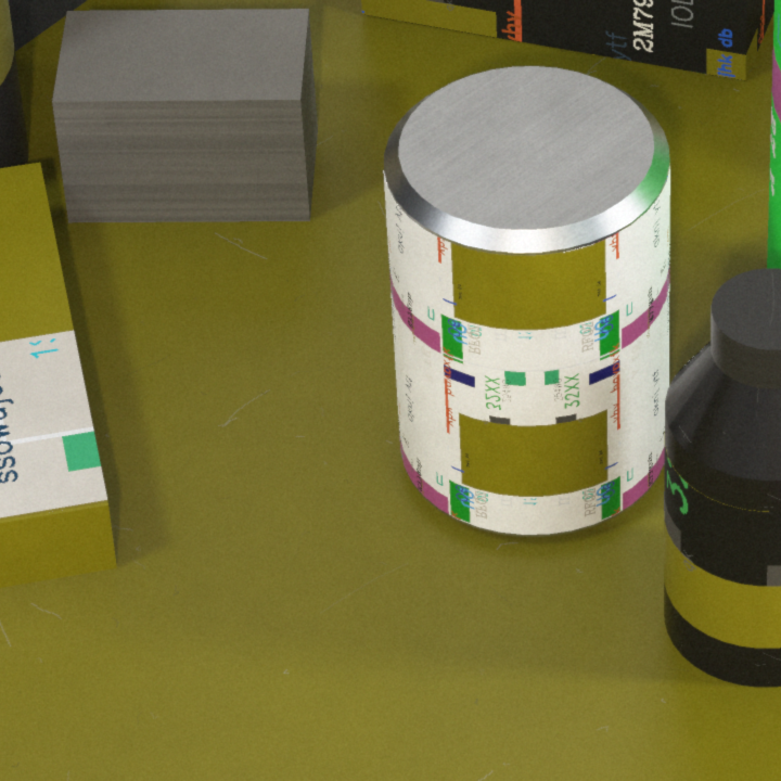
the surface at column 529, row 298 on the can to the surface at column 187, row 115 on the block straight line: 7 inches
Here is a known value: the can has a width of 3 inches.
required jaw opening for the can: 3 inches
